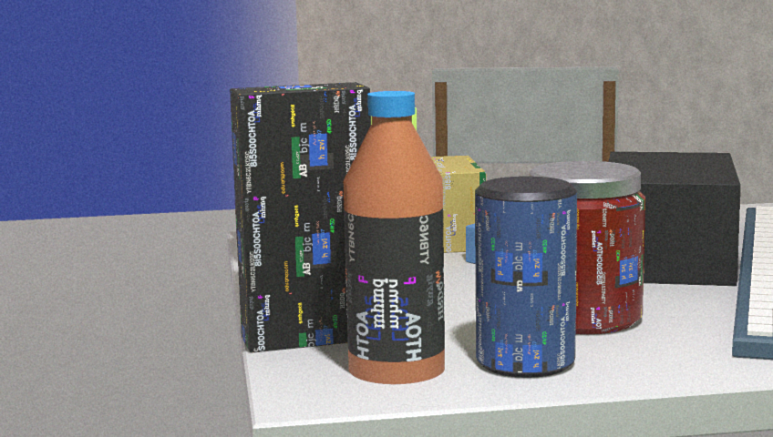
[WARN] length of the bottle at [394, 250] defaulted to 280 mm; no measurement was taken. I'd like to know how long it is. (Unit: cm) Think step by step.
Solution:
Depth ≈ 82.3 cm
Opposite edges: (391, 91), (396, 383)
Apparent span = √((396 - 391)² + (383 - 91)²) = 292 px
Focal length ≈ 1300 px
Physical span = depth × apparent span / focal length = 82.3 × 292 / 1300 = 18.5 cm
